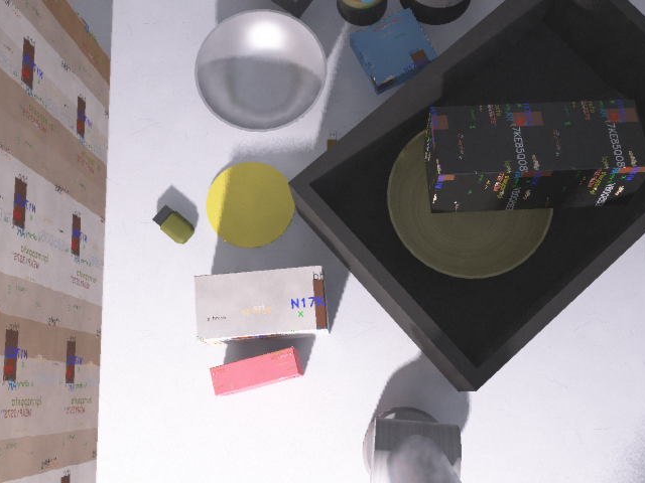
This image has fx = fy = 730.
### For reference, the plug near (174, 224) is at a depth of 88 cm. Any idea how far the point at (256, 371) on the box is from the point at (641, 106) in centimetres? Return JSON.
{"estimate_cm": 55.9}

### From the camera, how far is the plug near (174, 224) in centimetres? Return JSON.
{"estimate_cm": 88}

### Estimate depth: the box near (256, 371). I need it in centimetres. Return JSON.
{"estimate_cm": 78.3}

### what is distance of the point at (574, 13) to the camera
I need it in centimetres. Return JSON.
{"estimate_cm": 86.1}

